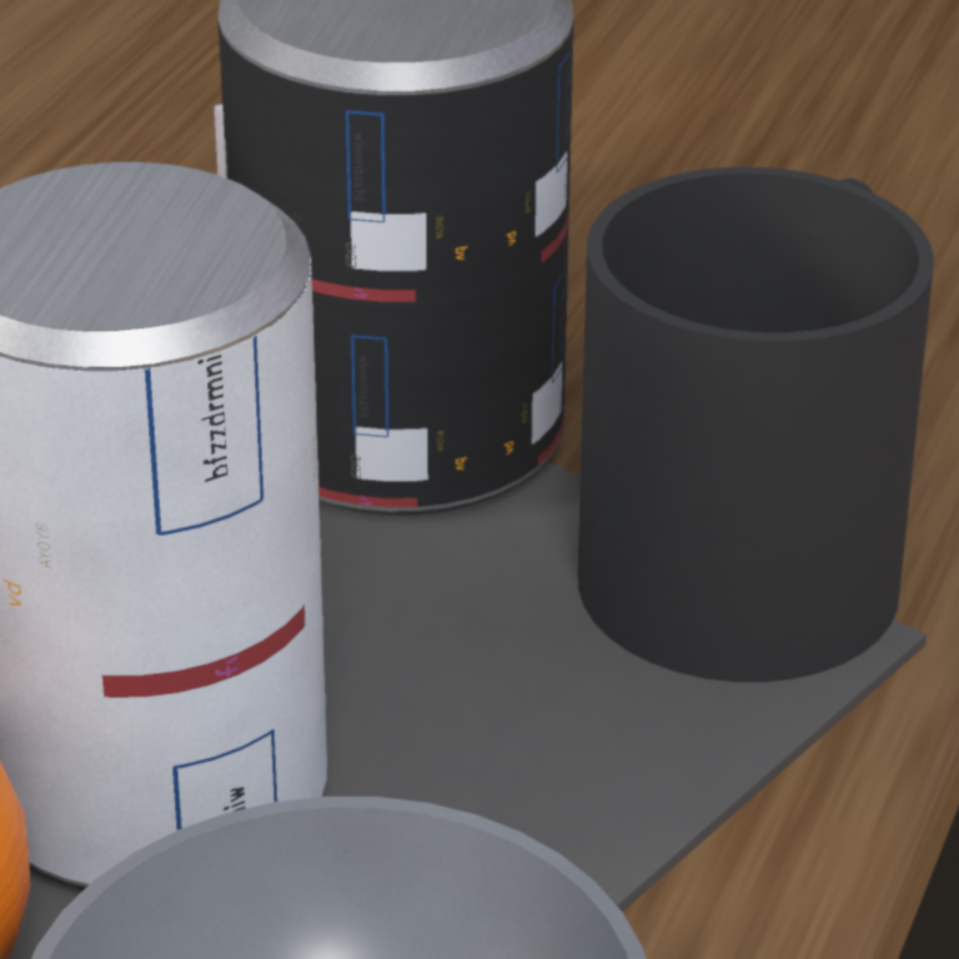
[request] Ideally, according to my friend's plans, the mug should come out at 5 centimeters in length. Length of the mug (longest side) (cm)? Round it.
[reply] 11 centimeters.
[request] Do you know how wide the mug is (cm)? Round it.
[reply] 7 centimeters.
